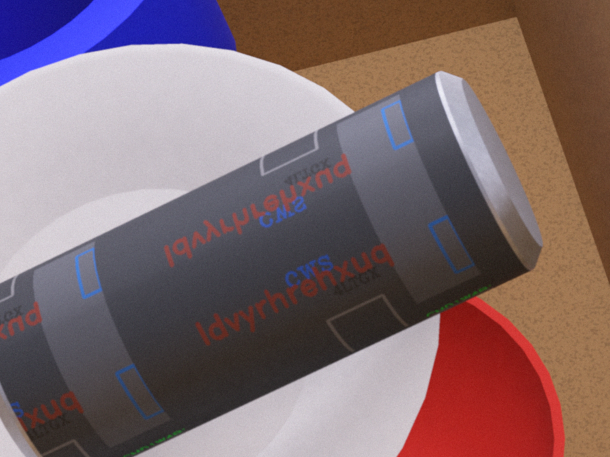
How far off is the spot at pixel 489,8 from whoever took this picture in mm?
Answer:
960 mm
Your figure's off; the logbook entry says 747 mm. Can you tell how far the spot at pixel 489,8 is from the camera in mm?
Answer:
747 mm
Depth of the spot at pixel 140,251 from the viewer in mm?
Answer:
521 mm
